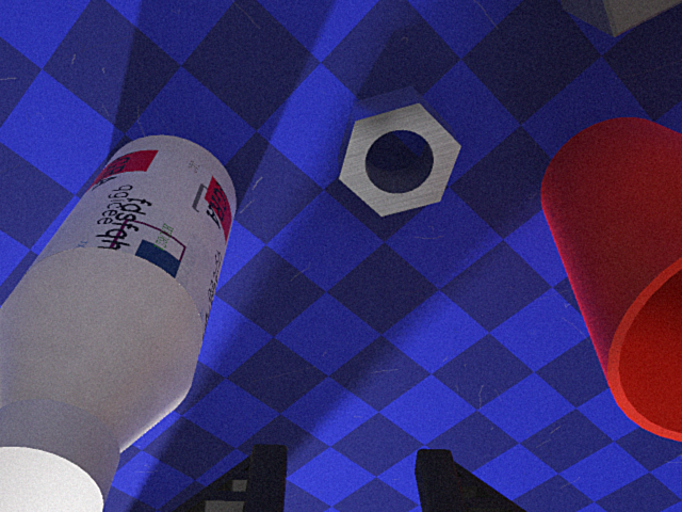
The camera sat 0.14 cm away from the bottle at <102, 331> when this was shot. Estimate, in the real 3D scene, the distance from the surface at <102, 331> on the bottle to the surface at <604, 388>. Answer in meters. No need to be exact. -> Approx. 0.25 m
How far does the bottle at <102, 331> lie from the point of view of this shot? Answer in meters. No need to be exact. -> About 0.14 m, going by the photo. Is 0.14 cm a typo?
